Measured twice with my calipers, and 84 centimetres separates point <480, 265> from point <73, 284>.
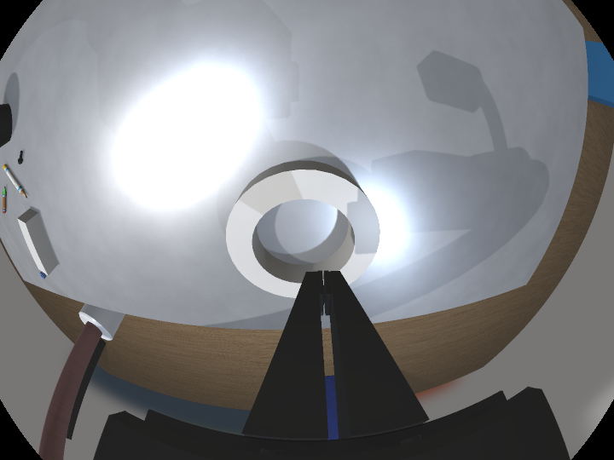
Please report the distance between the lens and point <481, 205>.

It's 22.6 centimetres away.

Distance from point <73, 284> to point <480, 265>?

I get 84 centimetres.

